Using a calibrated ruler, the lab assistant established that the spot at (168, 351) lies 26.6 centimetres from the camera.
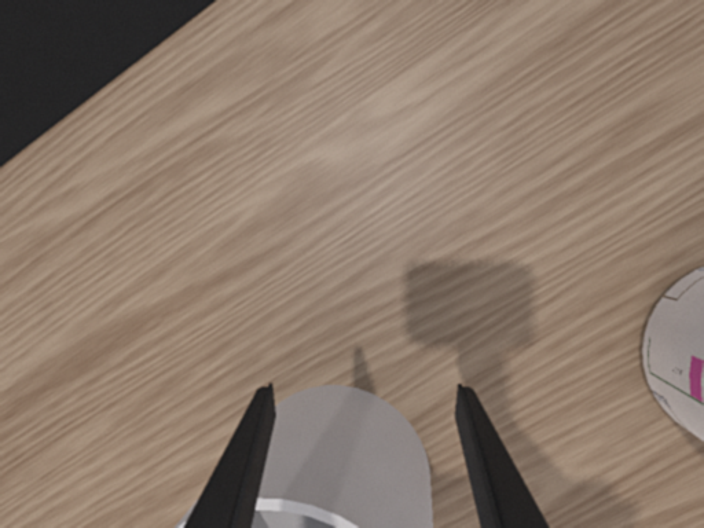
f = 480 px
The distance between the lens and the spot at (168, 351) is 26.6 centimetres.
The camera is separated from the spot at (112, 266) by 26.7 centimetres.
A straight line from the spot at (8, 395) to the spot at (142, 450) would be 8.7 centimetres long.
